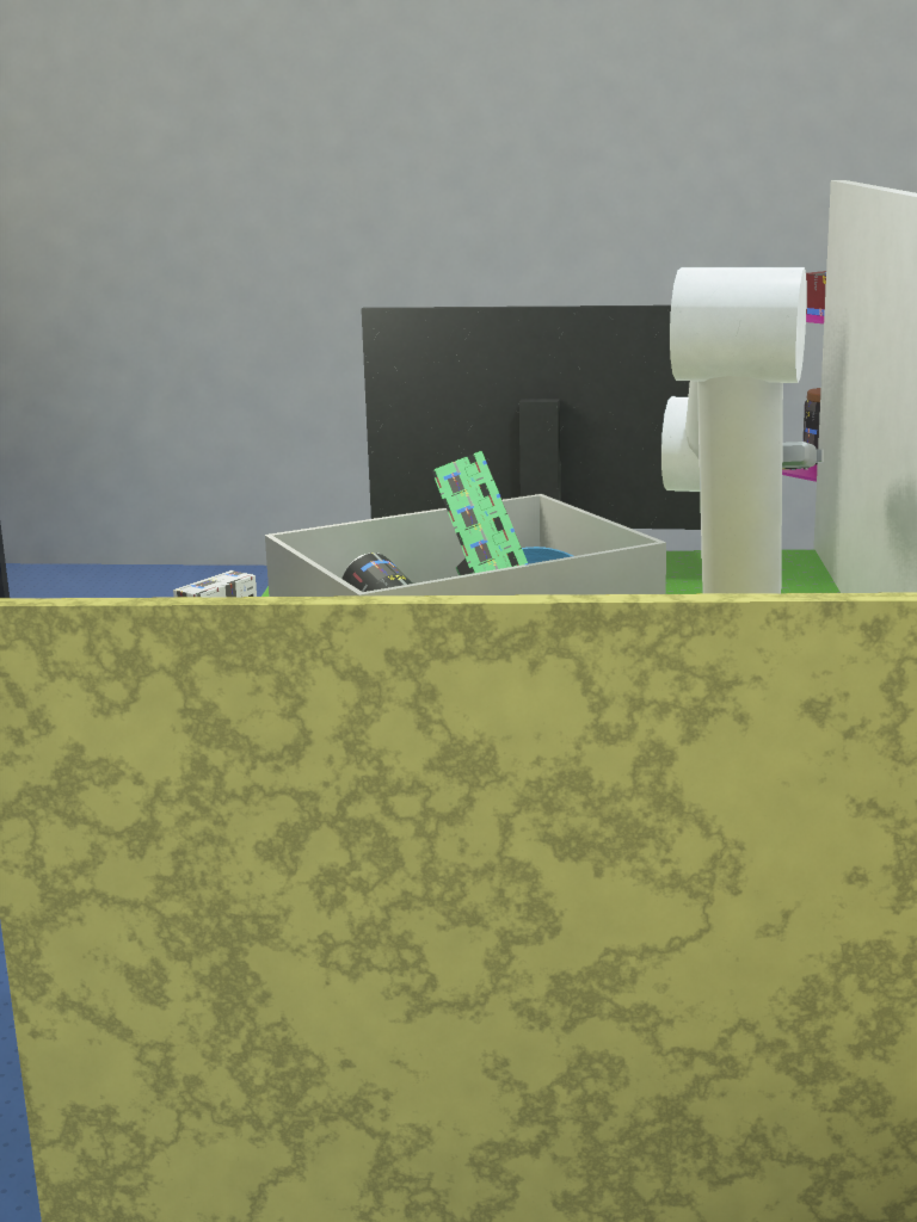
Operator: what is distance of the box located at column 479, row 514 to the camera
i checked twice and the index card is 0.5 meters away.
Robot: ~1.75 meters
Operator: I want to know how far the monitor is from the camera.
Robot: ~2.11 meters
